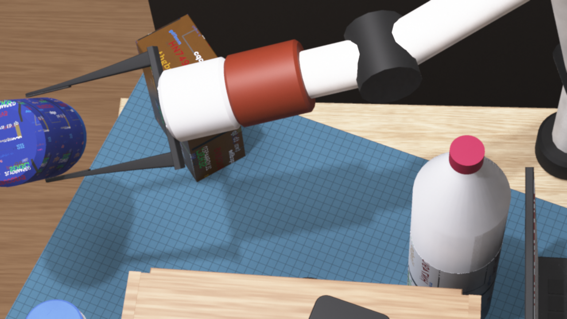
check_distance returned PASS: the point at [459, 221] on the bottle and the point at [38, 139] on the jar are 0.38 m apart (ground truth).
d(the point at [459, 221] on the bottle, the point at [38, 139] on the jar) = 0.38 m
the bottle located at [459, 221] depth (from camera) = 1.25 m
